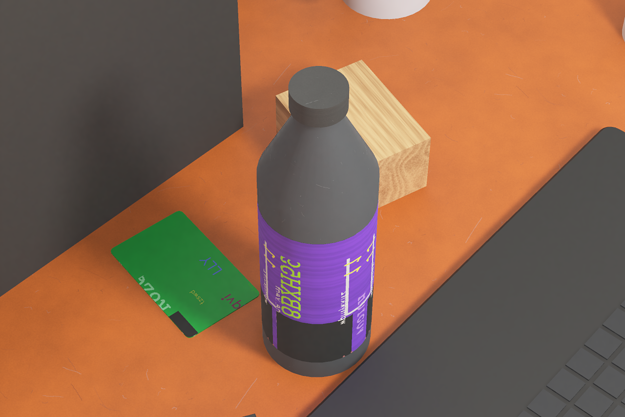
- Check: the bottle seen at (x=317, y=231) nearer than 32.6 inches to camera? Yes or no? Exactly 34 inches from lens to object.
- No
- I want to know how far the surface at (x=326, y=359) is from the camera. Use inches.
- About 37.9 inches
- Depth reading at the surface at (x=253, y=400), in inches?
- About 38 inches
